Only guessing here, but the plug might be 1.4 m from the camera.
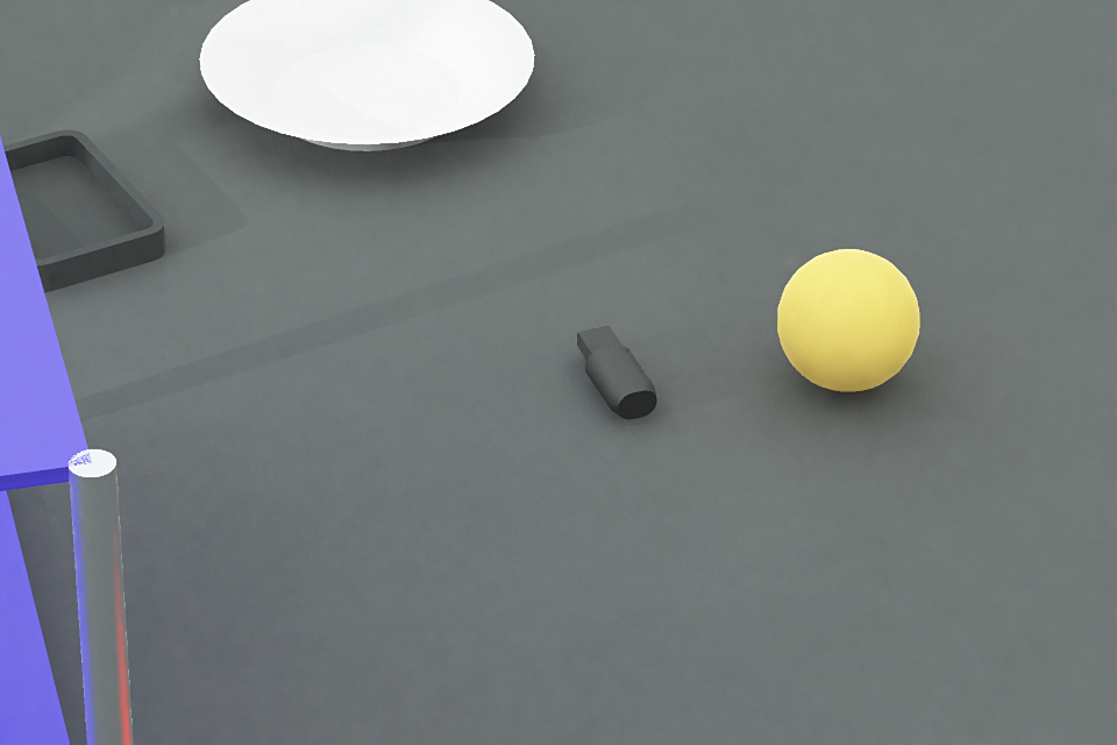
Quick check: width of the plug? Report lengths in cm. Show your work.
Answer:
Depth ≈ 160.0 cm
Endpoints: (594, 385), (635, 358)
Span in the image = √((635 − 594)² + (385 − 358)²) = 49 px
Focal length ≈ 4200 px
Physical span = depth × span in the image / focal length = 160.0 × 49 / 4200 = 1.9 cm
